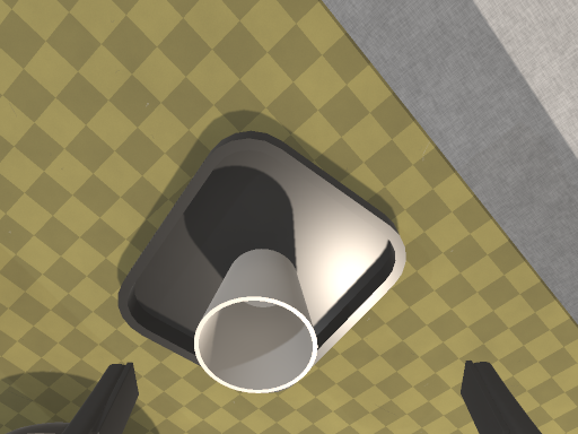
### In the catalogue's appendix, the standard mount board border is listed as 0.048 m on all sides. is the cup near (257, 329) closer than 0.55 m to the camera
Yes

